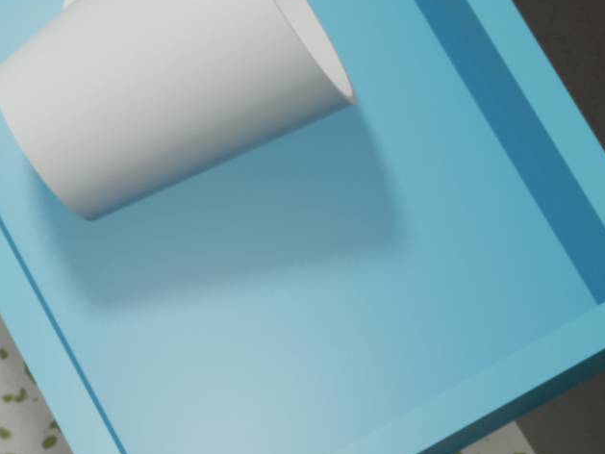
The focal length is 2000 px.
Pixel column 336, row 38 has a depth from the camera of 74.8 cm.
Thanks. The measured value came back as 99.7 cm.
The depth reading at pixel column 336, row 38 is 99.7 cm.
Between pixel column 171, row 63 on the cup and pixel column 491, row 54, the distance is 15 cm.
